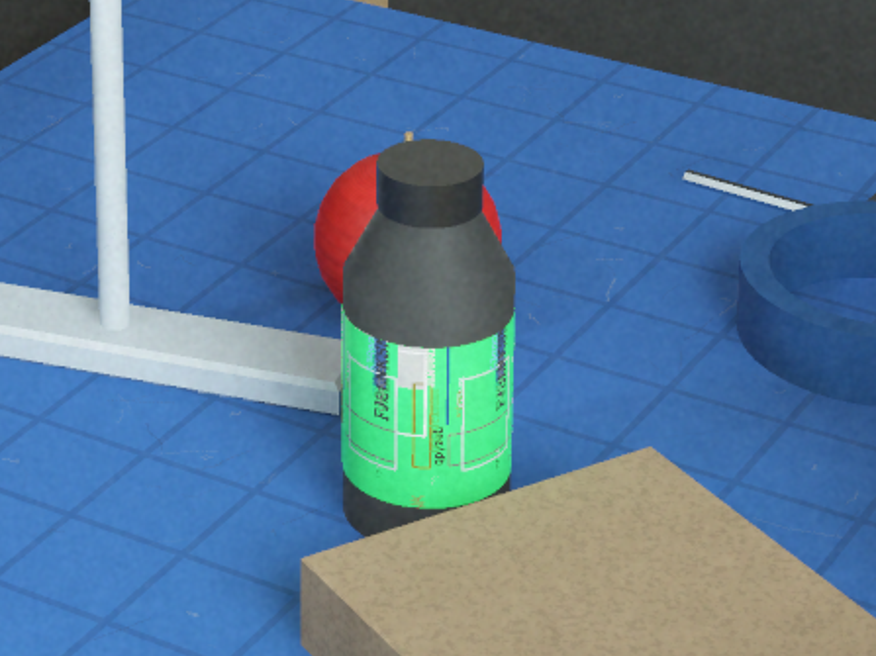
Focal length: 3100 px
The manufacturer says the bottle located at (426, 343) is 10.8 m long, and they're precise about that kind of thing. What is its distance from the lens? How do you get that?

10.8 m can't be right, so I'll go by the picture.
True size ≈ 10.8 cm
Endpoints: (429, 140), (429, 515)
Apparent size = 515 − 140 = 375 px
Distance from the camera = focal length × true size ÷ apparent size = 3100 × 10.8 ÷ 375 = 89.3 cm
